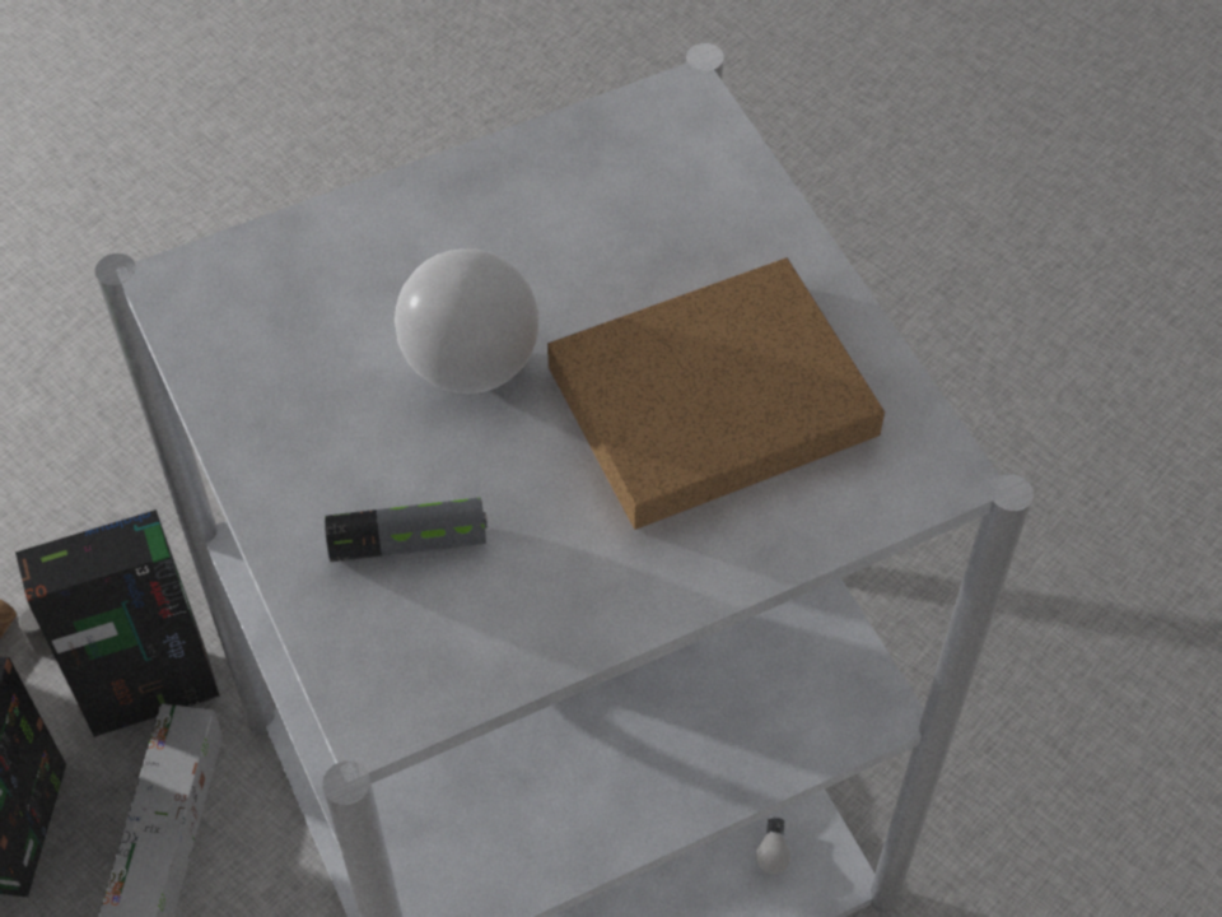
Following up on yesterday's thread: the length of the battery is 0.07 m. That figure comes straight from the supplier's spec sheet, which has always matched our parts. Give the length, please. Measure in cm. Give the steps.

Physical span = 7.0 cm (your figure)
So the length is 7.0 cm.
